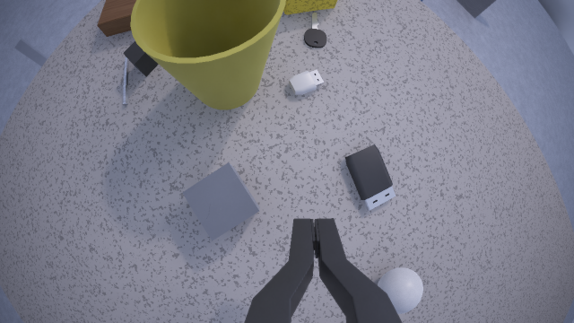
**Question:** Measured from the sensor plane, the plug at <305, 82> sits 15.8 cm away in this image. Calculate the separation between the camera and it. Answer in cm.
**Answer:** 15.8 centimetres

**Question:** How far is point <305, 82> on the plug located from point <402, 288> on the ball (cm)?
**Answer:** approximately 14.5 centimetres

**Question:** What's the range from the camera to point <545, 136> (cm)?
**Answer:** approximately 98.8 centimetres

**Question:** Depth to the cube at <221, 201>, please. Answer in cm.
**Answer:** approximately 12.1 centimetres

